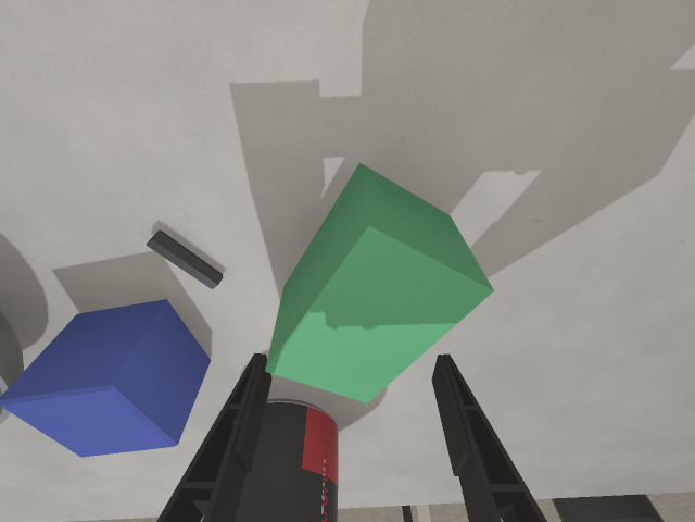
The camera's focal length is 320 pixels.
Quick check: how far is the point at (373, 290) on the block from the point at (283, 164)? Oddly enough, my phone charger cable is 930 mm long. 58 mm.
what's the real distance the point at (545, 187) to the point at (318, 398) 171 mm.
